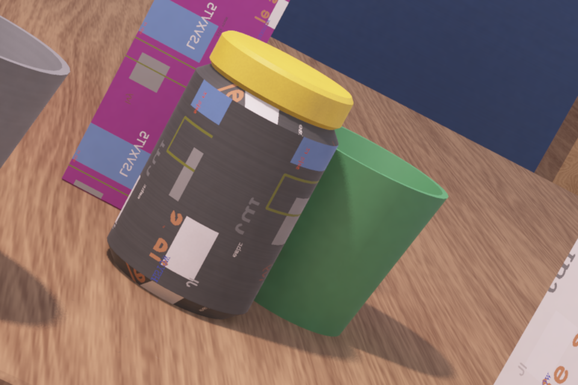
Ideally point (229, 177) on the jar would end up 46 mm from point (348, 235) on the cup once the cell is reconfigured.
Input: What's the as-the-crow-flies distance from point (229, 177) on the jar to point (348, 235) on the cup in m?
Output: 0.091 meters
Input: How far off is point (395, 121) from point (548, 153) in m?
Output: 1.389 meters
